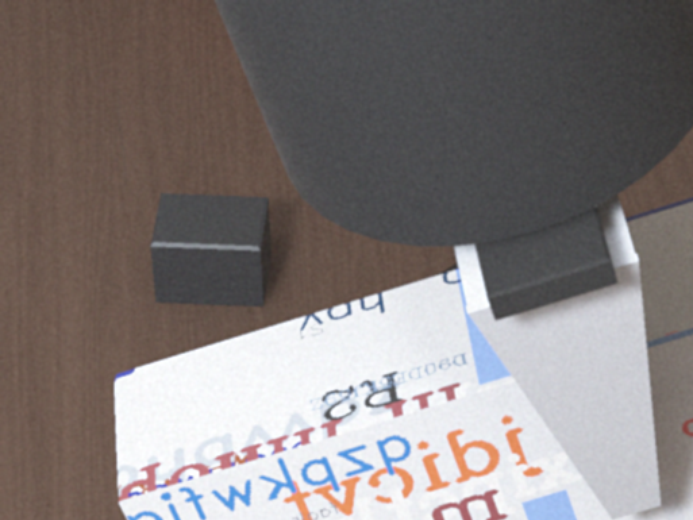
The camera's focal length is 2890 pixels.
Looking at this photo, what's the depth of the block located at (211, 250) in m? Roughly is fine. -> roughly 0.94 m
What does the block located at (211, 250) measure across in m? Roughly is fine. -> roughly 0.04 m
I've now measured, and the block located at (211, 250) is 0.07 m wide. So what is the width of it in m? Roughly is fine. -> 0.07 m
